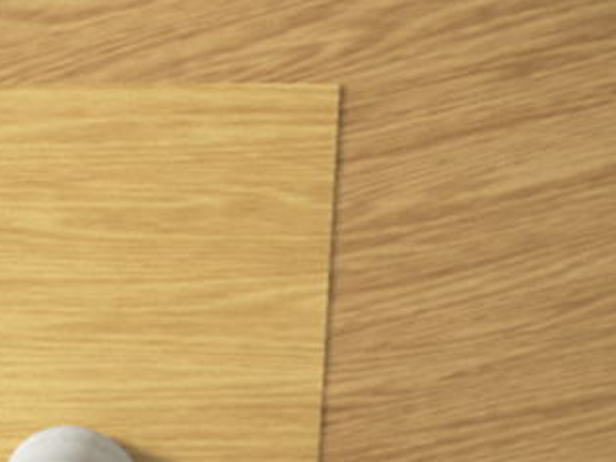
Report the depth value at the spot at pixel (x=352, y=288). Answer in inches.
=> Relative to the camera, the spot at pixel (x=352, y=288) sits at a depth of 12.4 inches.
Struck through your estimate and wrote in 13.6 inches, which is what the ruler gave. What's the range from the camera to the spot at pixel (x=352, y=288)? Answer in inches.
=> In camera coordinates, the spot at pixel (x=352, y=288) has a depth of 13.6 inches.
